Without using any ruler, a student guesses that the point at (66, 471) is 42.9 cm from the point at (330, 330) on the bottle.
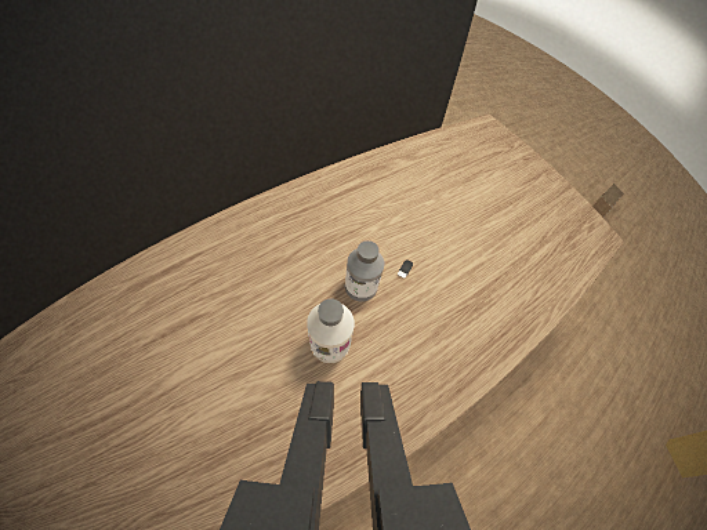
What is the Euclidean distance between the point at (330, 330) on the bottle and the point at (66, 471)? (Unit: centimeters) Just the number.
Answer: 53.3
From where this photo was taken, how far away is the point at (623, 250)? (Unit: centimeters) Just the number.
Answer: 155.2
